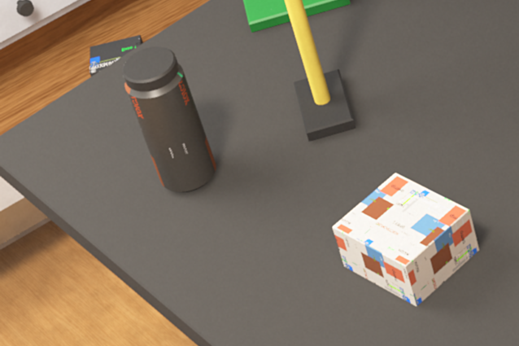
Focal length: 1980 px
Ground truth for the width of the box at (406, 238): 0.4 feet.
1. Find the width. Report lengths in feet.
0.4 feet
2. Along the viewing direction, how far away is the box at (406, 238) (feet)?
6.7 feet
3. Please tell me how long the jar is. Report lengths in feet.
0.6 feet
